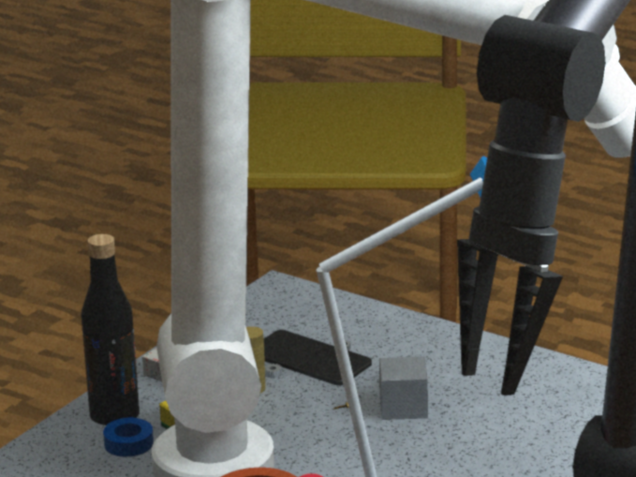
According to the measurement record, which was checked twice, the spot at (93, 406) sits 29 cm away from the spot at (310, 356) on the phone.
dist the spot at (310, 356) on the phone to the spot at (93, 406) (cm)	29
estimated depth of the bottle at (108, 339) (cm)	258
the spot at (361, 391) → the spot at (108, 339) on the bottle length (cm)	32
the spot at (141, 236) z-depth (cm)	456
